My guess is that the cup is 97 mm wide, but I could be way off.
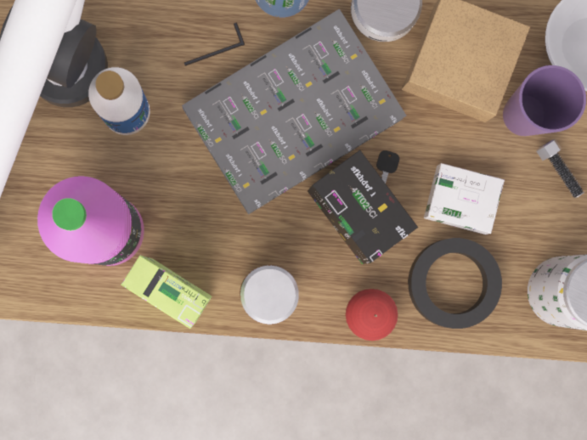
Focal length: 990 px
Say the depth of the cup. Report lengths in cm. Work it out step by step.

True size ≈ 9.5 cm
Endpoints: (504, 105), (585, 94)
Apparent size = √((585 - 504)² + (105 - 94)²) = 82 px
Distance from the camera = focal length × true size / apparent size = 990 × 9.5 / 82 = 114.7 cm
